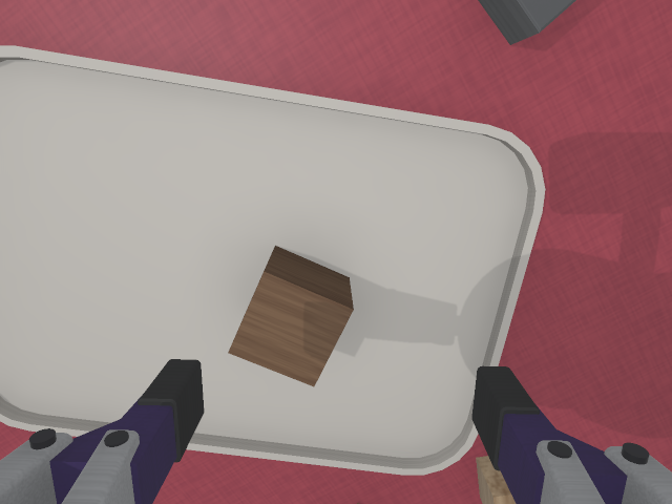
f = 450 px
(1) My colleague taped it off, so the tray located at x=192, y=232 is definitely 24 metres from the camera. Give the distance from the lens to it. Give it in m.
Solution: 24 metres can't be right. It looks like about 0.23 metres.
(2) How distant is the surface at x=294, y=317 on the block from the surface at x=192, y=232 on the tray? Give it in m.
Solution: 0.075 metres
